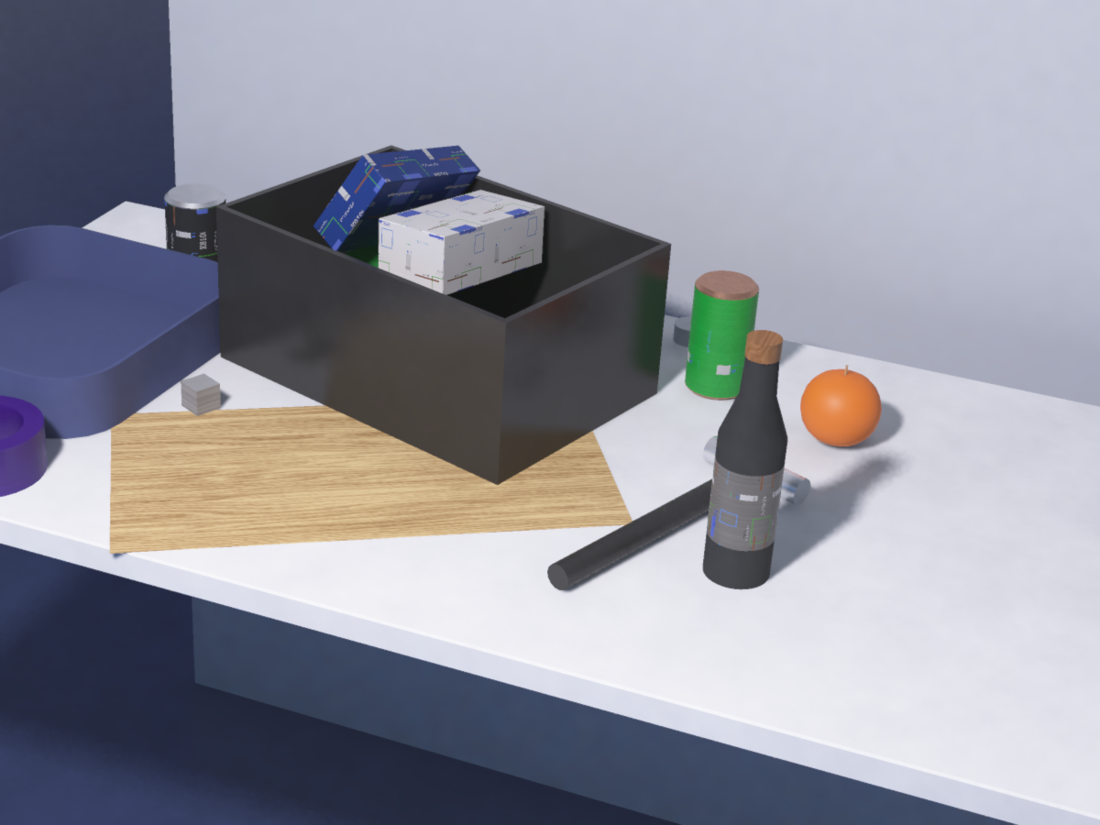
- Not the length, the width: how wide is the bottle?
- Approximately 6 centimetres.
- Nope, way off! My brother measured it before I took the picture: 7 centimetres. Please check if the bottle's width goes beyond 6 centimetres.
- yes
